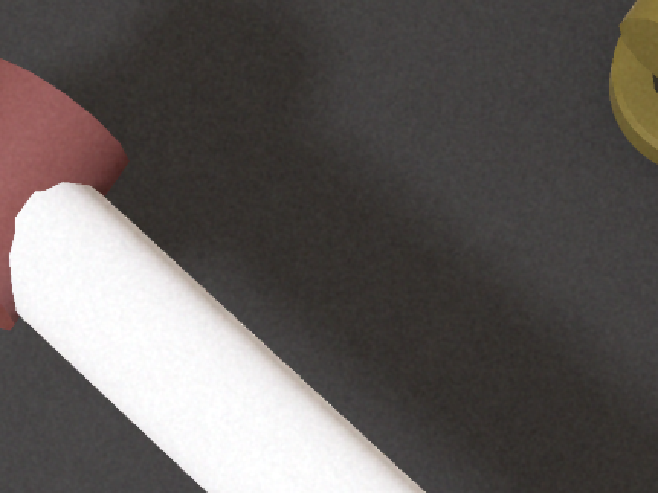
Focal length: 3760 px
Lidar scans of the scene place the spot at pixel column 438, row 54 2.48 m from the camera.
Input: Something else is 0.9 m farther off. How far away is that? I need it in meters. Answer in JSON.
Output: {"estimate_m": 3.38}
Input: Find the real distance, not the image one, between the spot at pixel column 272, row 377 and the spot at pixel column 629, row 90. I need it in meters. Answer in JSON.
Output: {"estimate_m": 0.47}
